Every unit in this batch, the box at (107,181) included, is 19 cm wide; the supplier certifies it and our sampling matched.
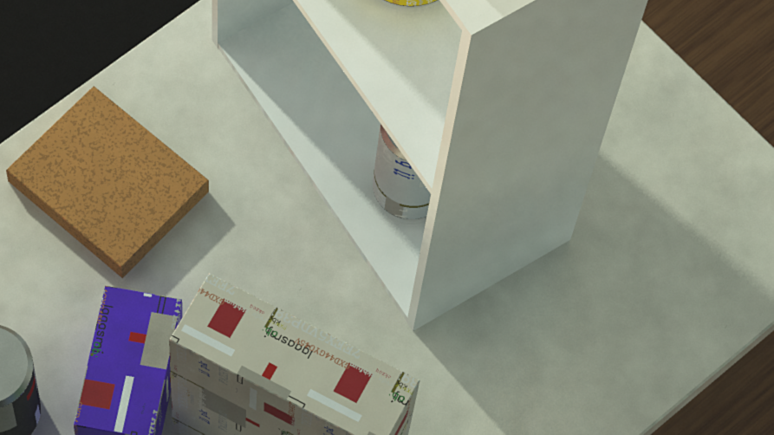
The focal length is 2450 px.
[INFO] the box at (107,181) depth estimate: 285 cm
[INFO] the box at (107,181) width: 19 cm
